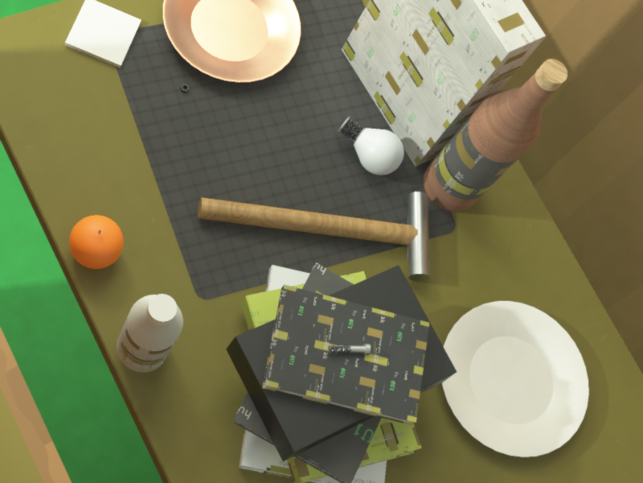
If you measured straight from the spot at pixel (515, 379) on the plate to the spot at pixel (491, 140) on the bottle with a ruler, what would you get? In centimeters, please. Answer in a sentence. It comes to 30 centimetres.
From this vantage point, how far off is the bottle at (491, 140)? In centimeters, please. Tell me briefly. Around 141 centimetres.
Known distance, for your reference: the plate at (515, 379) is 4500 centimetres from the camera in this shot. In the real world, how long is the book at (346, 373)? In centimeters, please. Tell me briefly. 17 centimetres.
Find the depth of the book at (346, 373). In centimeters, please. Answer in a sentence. The camera is 133 centimetres from the book at (346, 373).
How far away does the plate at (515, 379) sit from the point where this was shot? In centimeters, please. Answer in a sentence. That 4500 centimetres doesn't fit this picture. I'd estimate 151 centimetres.
